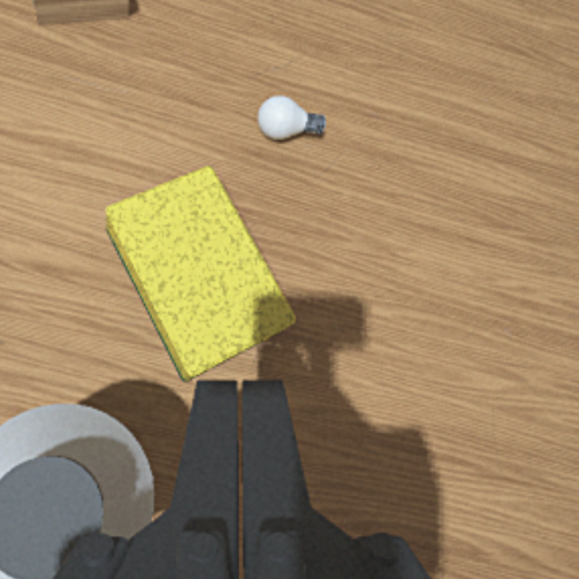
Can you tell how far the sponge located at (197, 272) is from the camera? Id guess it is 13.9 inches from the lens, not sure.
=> 11 inches
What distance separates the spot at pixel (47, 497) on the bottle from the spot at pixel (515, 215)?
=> 12.8 inches
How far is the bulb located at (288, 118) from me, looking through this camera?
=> 12.8 inches
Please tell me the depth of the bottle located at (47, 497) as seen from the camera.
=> 5.9 inches
